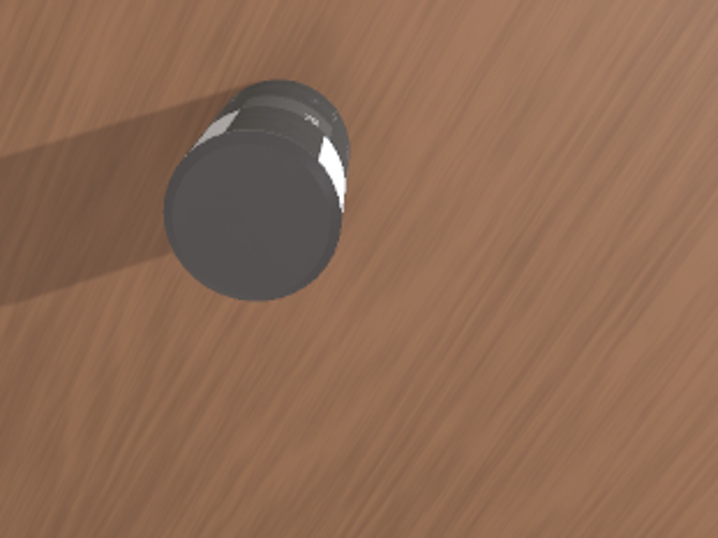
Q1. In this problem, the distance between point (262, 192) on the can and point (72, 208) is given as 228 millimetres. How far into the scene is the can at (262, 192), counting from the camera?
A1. The camera is separated from the can at (262, 192) by 470 millimetres.

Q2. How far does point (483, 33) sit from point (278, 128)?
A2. A string stretched from point (278, 128) to point (483, 33) would measure 187 millimetres.

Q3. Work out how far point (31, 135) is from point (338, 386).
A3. The segment joining point (31, 135) and point (338, 386) has a length of 269 millimetres.

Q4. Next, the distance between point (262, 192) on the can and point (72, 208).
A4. Measured in 3D, the distance from point (262, 192) on the can to point (72, 208) is 228 millimetres.

